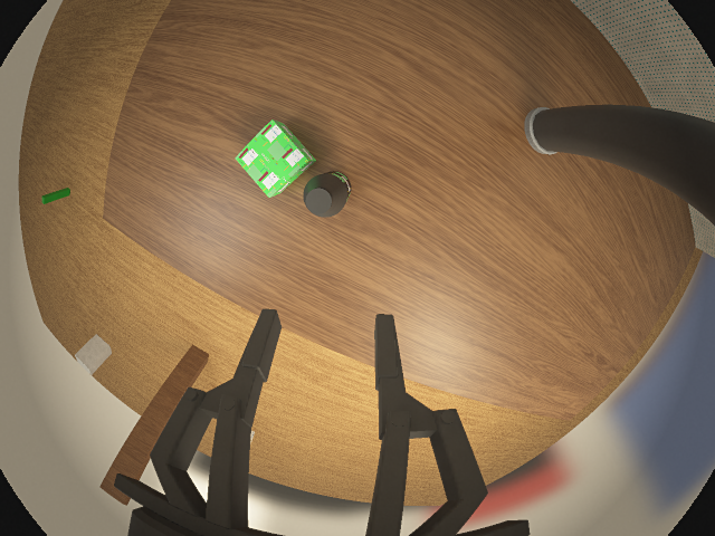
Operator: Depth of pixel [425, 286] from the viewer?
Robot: Depth: 0.476 meters.
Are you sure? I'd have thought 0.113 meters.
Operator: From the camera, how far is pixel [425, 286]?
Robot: The camera is 0.476 meters from pixel [425, 286].
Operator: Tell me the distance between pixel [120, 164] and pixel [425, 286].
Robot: roughly 0.751 meters
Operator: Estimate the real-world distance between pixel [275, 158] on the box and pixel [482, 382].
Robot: 0.708 meters
